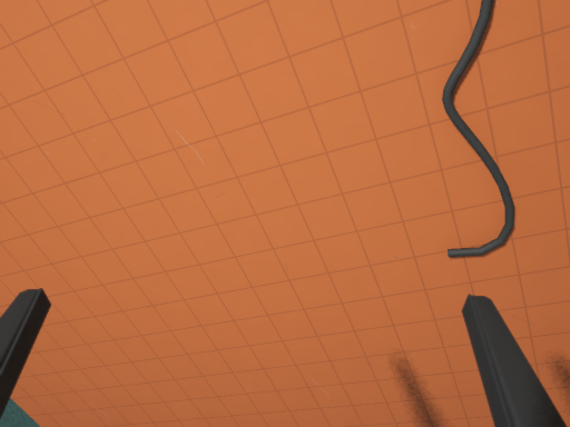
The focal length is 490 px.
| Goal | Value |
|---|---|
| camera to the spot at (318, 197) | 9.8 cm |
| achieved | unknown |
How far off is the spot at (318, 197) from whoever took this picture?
Depth: 33.8 cm.
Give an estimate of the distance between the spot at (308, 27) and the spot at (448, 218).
Straight line: 15.4 cm.
